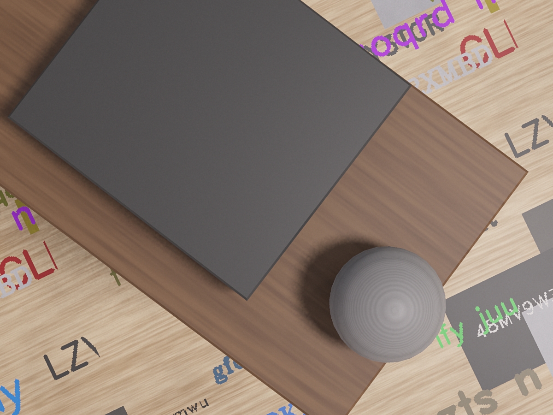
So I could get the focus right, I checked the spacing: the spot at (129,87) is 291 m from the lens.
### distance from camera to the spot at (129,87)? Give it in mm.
It looks closer to 291 mm, so I'd double-check that 291 m.

